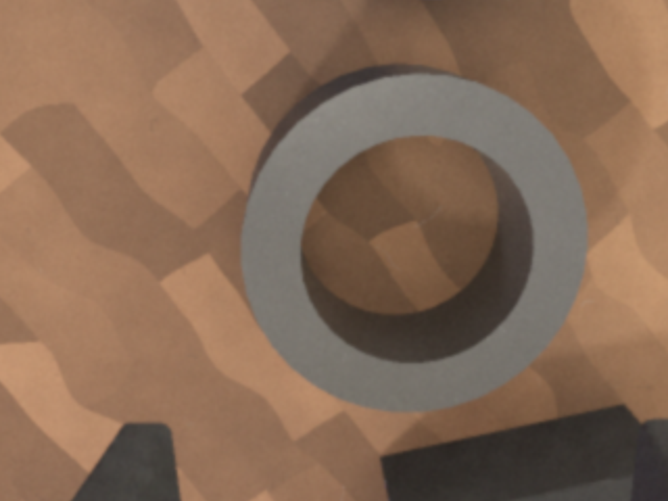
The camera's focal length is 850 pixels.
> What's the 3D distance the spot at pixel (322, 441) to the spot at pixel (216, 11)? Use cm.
16.8 cm
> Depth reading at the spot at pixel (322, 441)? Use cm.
34.1 cm
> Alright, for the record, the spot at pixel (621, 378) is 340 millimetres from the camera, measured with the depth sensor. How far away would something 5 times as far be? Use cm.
170 cm
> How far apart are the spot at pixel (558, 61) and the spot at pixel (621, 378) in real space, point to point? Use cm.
13.1 cm
